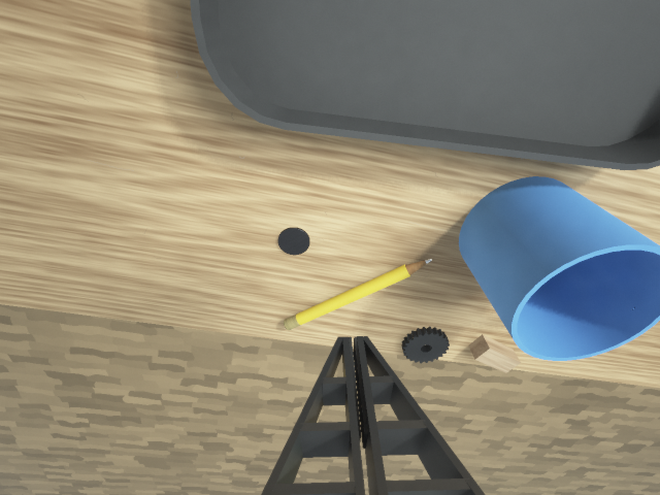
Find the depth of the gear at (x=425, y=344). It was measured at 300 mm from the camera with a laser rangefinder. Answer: That's 300 mm.
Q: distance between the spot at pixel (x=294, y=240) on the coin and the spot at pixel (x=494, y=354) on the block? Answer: 209 mm
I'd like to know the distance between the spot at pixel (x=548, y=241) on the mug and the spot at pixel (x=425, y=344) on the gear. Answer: Straight line: 161 mm.
